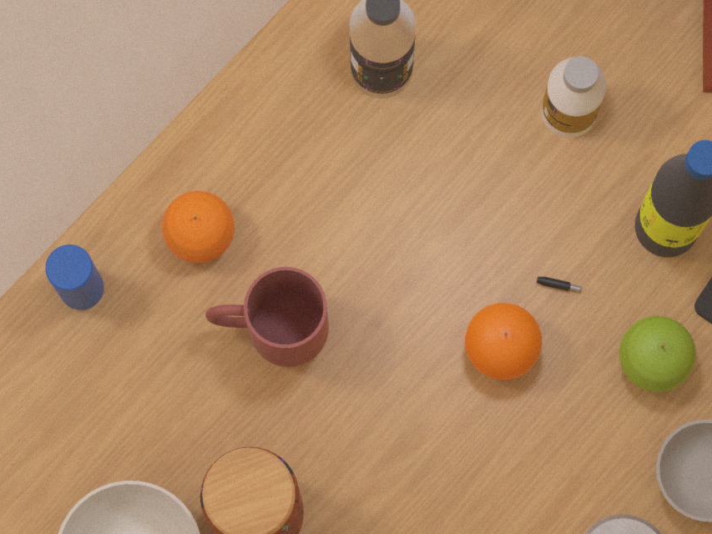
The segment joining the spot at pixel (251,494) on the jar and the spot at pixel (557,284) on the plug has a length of 37 cm.
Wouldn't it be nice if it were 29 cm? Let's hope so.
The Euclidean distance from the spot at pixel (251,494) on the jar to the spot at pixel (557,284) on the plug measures 37 cm.
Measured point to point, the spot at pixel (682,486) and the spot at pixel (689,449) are 3 cm apart.
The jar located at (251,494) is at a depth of 175 cm.
